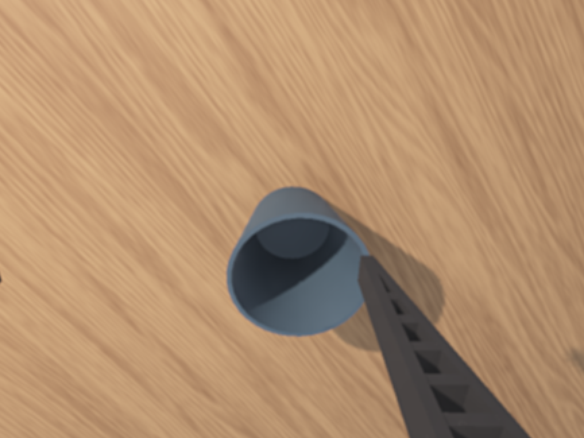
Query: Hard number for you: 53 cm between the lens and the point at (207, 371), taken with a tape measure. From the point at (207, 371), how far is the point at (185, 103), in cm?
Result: 32.5 cm.
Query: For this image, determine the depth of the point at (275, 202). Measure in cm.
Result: 37.8 cm.
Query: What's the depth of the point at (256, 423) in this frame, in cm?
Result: 57.3 cm.
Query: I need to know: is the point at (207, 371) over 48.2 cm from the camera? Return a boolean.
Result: True
